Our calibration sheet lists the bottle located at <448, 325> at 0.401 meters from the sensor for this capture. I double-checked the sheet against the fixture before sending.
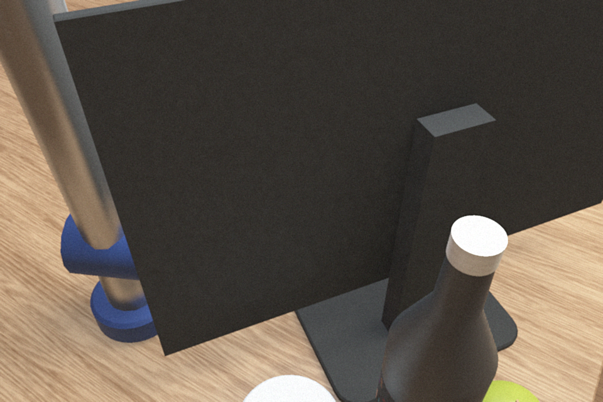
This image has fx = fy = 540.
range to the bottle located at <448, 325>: 0.401 meters.
